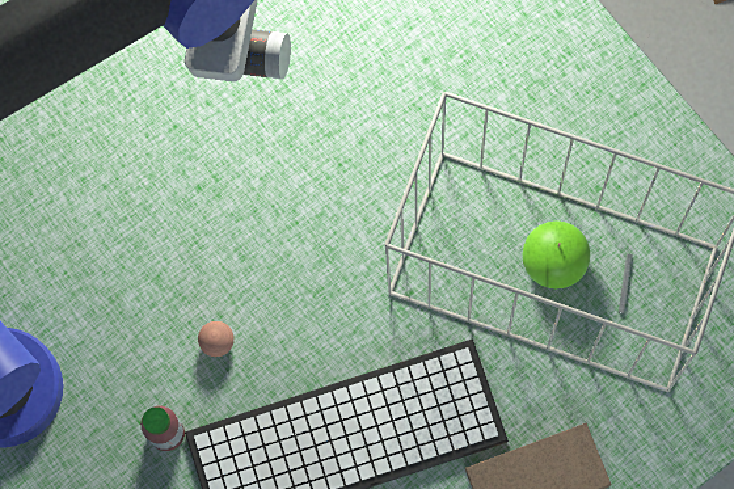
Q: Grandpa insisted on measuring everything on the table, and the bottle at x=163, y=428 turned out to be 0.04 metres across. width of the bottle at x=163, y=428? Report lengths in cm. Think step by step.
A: True size = 4.0 cm (as stated)
Answer: 4.0 cm
